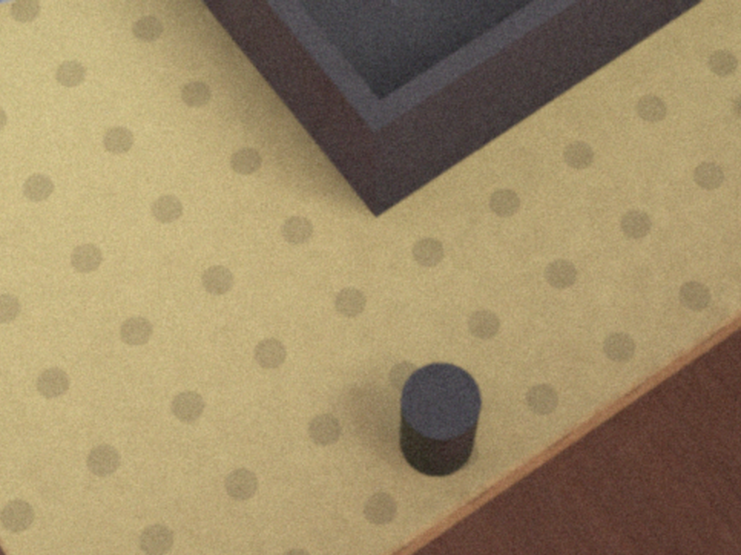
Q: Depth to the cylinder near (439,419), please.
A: 21.2 inches.
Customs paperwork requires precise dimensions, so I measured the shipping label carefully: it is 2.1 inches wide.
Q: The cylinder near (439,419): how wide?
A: 1.1 inches.
